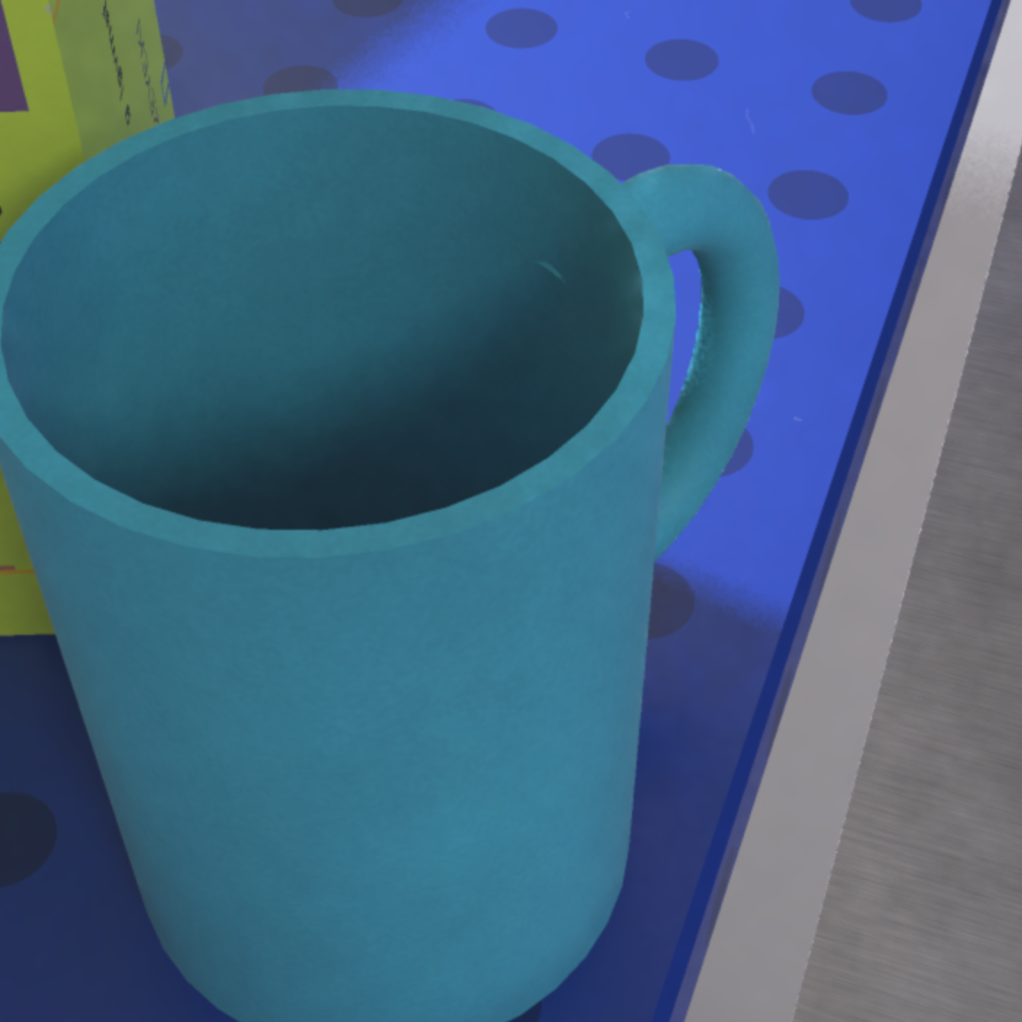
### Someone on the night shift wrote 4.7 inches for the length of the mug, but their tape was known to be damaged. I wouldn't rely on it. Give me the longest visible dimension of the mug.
About 4.4 inches.

